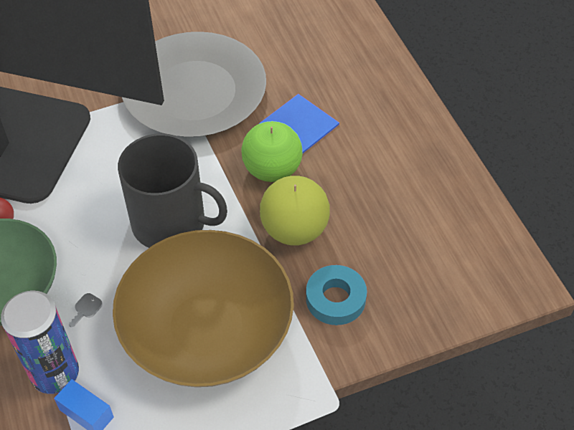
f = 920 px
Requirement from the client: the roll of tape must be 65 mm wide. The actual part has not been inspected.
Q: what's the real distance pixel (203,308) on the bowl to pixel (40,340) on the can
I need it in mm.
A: About 211 mm.
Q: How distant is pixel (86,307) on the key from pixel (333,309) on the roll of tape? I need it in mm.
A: Straight line: 282 mm.
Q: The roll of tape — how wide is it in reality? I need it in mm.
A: It measures about 68 mm.
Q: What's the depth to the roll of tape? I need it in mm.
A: Looks like 1029 mm.
